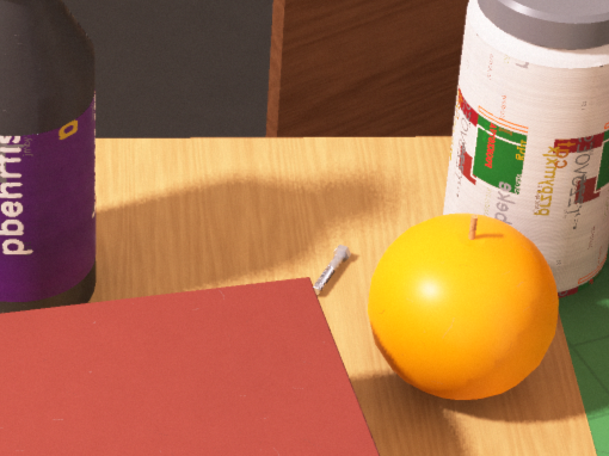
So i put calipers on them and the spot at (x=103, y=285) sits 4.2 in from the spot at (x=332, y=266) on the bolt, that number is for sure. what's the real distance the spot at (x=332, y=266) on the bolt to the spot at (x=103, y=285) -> 4.2 in
